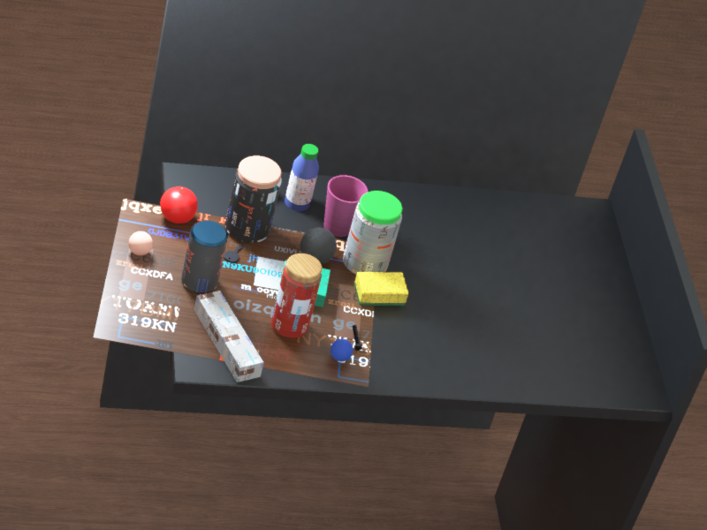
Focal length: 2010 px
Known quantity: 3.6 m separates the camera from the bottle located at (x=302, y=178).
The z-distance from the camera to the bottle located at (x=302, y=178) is 3.6 m.
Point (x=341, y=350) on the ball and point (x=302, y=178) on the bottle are 0.4 m apart.
